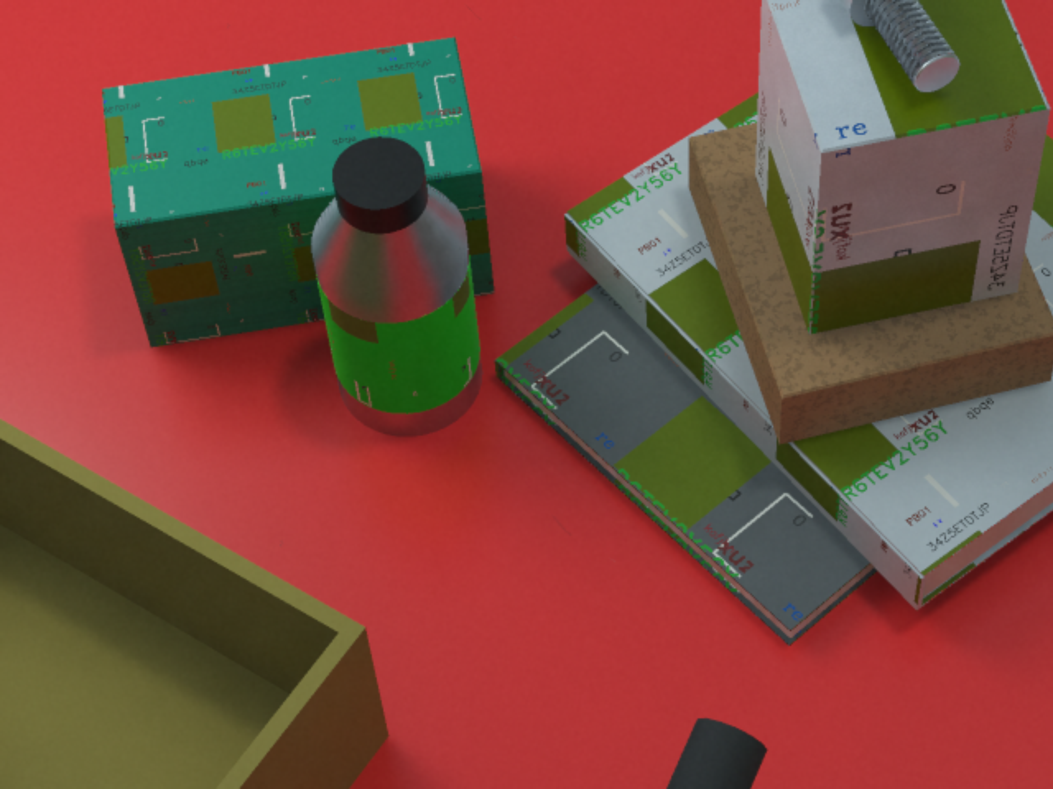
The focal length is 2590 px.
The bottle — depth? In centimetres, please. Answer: 85 centimeters
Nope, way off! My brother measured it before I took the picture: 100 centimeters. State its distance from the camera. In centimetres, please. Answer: 100 centimeters
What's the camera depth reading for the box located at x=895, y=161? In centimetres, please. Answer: 94 centimeters
